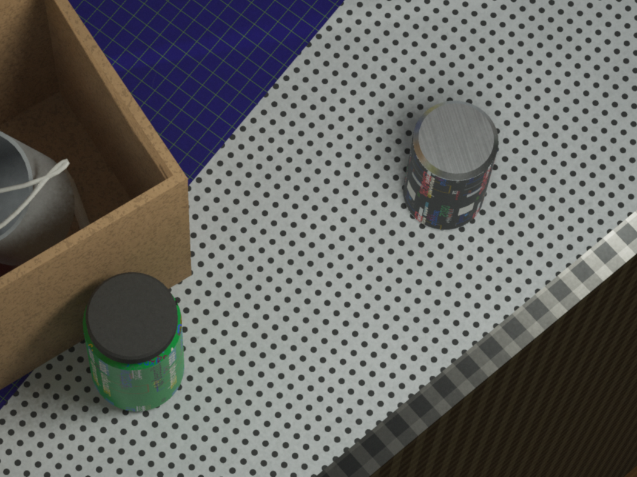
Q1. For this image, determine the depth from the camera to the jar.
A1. 1.84 m

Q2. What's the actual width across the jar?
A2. 0.07 m

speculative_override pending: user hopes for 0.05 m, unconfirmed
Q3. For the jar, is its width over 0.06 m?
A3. Yes

